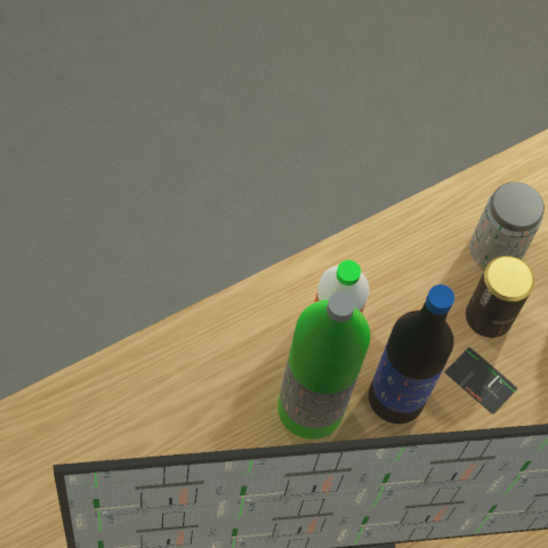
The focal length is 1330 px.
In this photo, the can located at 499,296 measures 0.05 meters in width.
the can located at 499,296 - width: 0.05 meters
